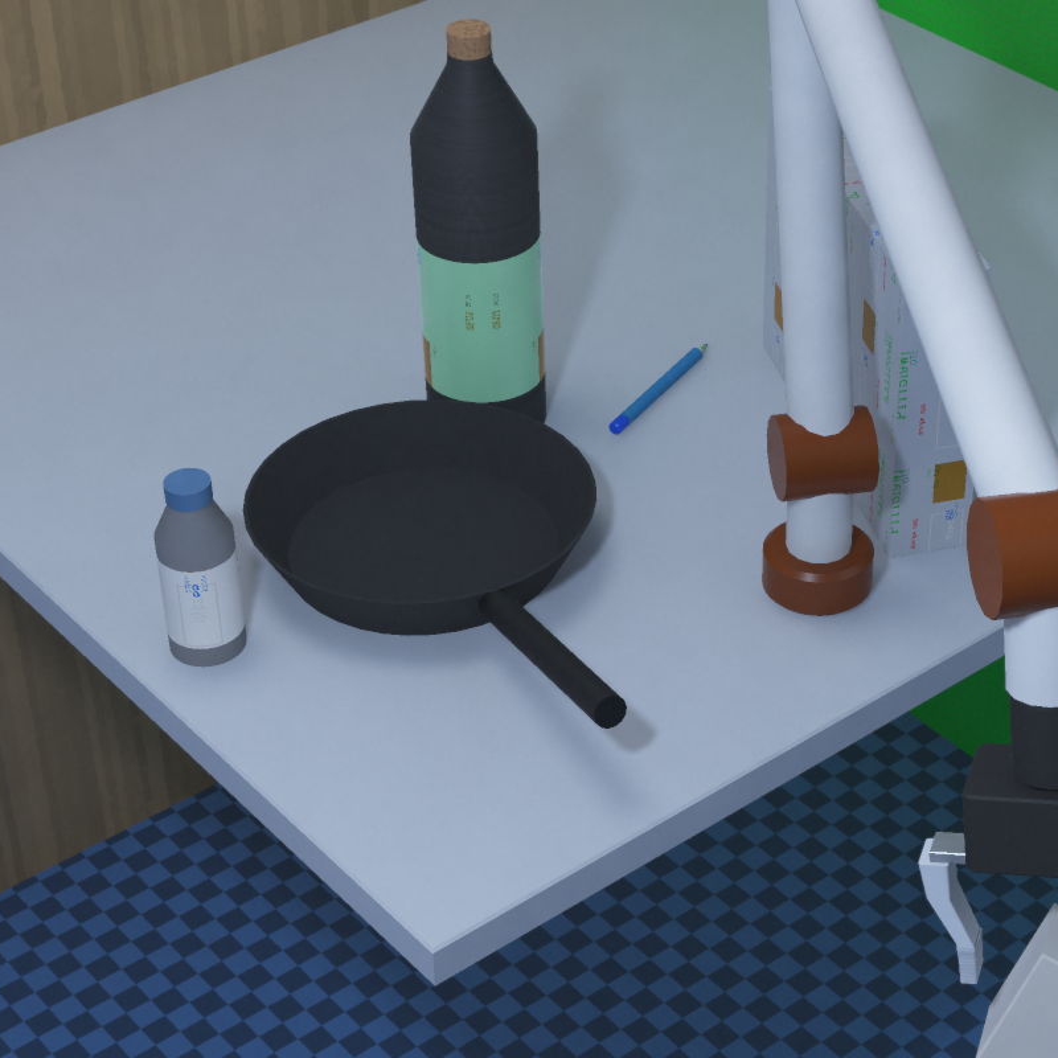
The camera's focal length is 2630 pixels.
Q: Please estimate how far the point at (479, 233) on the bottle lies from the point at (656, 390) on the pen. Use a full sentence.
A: Taking depth into account, the point at (479, 233) on the bottle and the point at (656, 390) on the pen are 0.22 meters apart.
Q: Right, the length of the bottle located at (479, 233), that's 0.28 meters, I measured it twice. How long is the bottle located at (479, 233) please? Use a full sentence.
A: The span of the bottle located at (479, 233) along its longest direction is 0.28 meters.
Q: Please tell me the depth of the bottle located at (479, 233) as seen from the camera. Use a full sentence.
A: The depth at the bottle located at (479, 233) is 1.81 meters.
